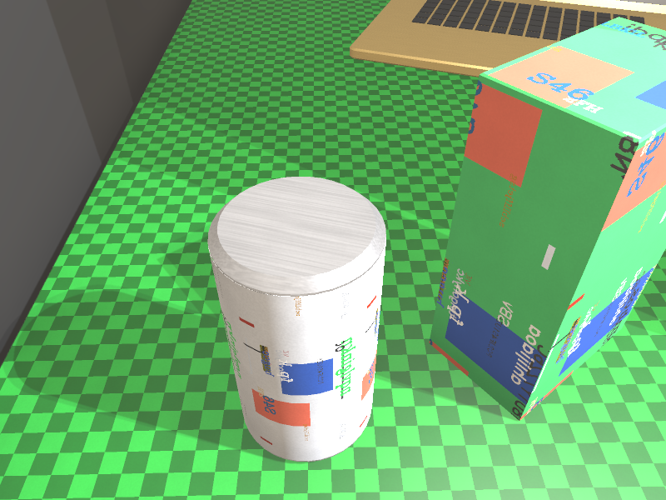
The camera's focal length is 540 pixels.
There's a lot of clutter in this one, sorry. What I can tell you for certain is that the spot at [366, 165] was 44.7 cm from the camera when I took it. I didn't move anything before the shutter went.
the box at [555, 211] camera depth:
20.2 cm
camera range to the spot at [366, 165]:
44.7 cm
